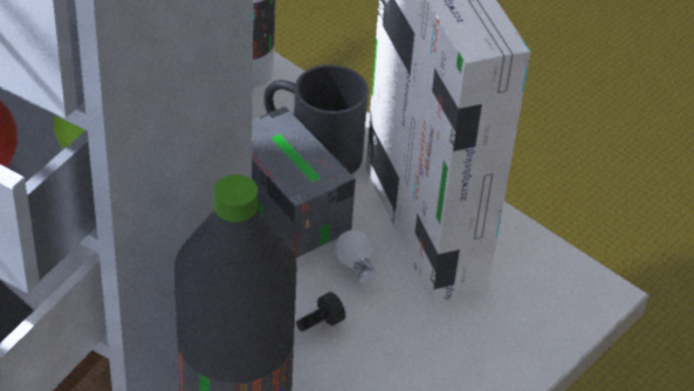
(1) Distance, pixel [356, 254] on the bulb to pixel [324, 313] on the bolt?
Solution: About 7 centimetres apart.
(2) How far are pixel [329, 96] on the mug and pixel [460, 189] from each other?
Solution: They're about 26.3 centimetres apart.
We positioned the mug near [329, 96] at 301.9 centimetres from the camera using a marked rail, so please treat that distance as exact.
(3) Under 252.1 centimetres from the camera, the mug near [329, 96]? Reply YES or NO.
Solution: NO.
